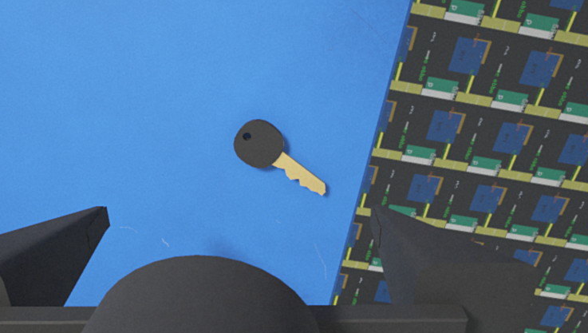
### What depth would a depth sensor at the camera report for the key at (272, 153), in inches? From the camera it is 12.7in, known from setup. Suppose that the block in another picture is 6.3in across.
12.7in

